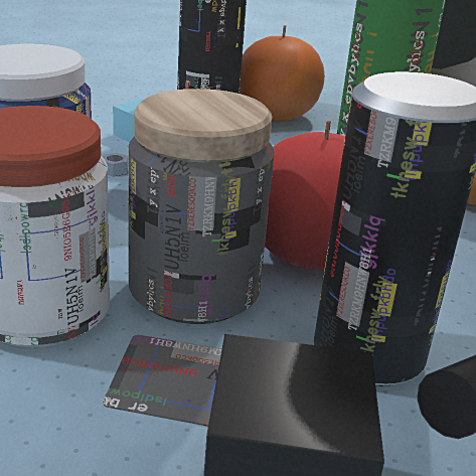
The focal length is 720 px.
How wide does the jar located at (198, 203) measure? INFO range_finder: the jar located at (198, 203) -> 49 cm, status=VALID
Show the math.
Distance = 49.0 cm (as stated)
Edge pixels: (128, 206), (268, 206)
Apparent size = 268 − 128 = 140 px
True size = distance × apparent size / focal length = 49.0 × 140 / 720 = 9.5 cm
